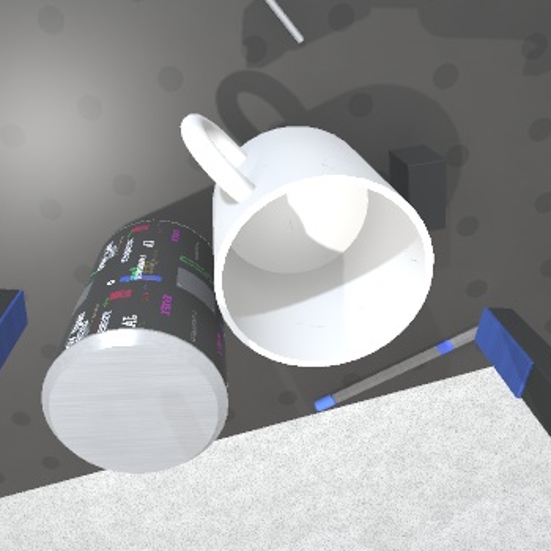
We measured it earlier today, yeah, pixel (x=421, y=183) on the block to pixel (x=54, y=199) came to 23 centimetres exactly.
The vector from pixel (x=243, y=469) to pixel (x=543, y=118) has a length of 195 centimetres.
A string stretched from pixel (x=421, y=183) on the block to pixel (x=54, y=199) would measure 23 centimetres.
